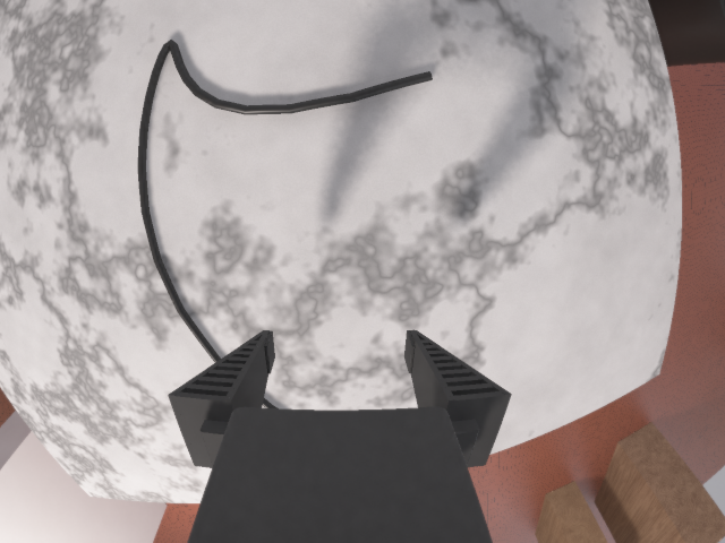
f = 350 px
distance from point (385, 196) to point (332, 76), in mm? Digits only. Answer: 71
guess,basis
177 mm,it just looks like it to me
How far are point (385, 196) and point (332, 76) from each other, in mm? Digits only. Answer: 71
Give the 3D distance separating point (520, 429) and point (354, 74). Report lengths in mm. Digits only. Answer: 294
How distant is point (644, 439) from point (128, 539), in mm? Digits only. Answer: 2809
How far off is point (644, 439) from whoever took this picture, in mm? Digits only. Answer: 1401
